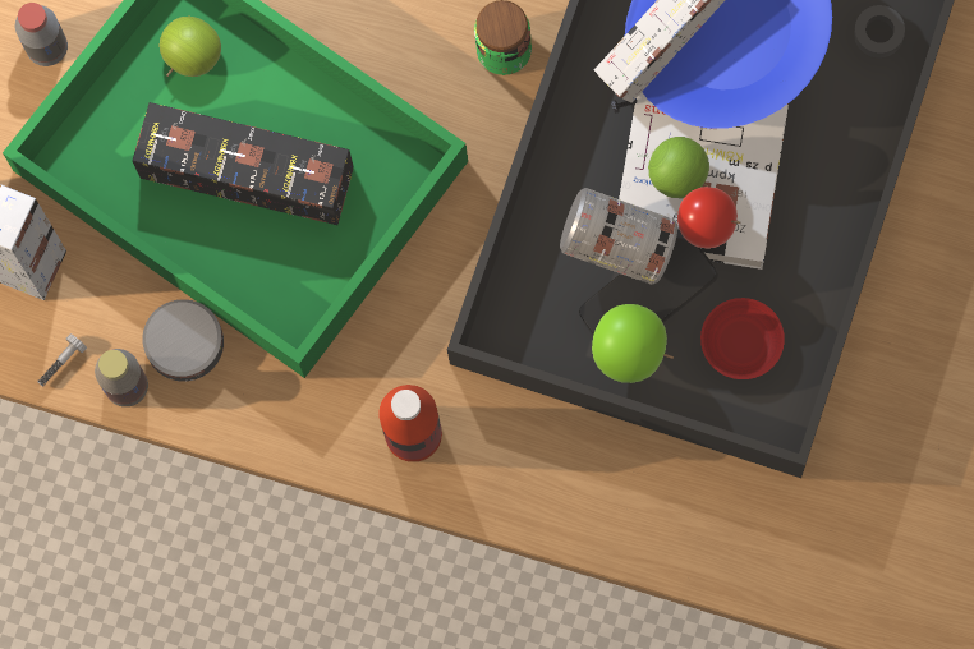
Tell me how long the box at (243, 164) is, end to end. 0.23 metres
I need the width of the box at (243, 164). 0.08 metres
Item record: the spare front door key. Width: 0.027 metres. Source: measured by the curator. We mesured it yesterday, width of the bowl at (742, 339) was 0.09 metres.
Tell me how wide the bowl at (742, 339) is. 0.09 metres
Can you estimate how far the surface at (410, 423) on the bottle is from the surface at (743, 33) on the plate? 0.58 metres
